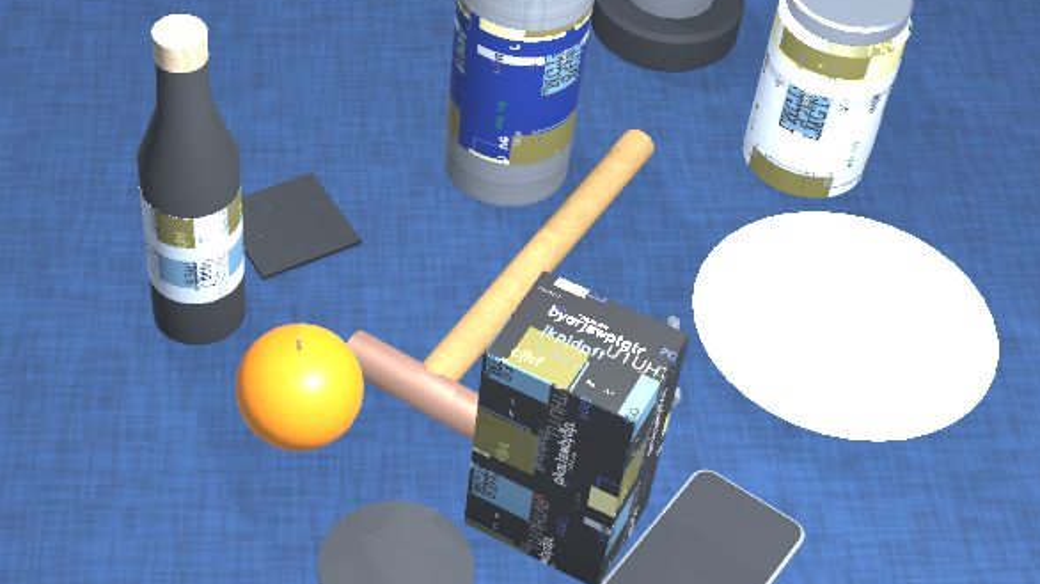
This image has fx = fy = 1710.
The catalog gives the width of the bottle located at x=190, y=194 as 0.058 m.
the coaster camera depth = 0.98 m
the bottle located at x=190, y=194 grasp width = 0.058 m
